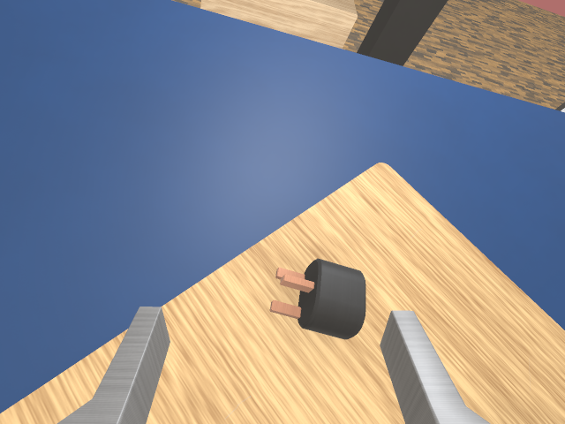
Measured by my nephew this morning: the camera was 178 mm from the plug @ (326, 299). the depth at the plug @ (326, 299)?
178 mm
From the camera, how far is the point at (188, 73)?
293 mm
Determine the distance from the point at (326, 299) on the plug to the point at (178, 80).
231 mm
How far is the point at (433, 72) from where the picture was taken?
2499 mm
